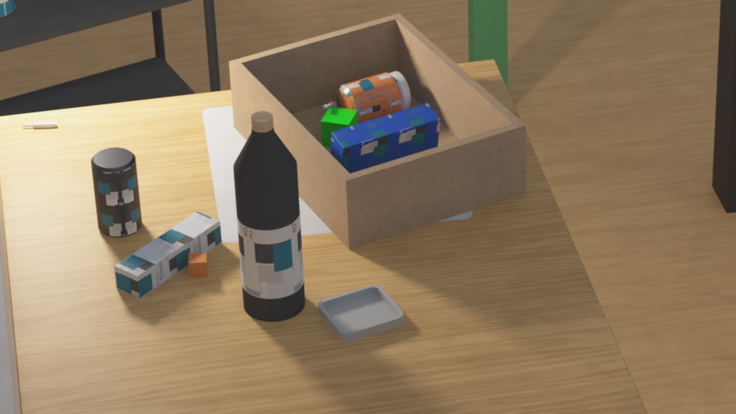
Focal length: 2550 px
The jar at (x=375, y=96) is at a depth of 4 m.
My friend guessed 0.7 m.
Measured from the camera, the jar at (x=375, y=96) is 4 m away.
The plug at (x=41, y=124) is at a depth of 4 m.
